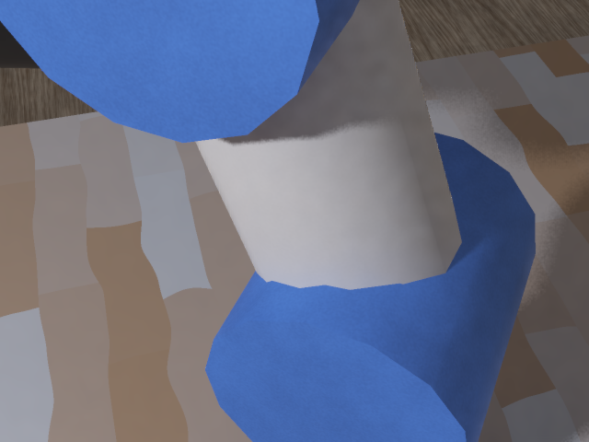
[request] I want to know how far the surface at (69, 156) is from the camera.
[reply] about 55 cm
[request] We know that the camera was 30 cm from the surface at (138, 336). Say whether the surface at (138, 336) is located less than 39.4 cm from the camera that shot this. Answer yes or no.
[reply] yes
